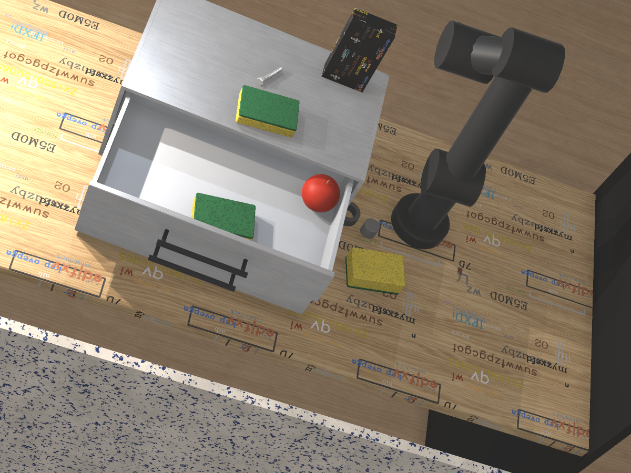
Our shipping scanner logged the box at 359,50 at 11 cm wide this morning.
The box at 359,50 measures 11 cm across.
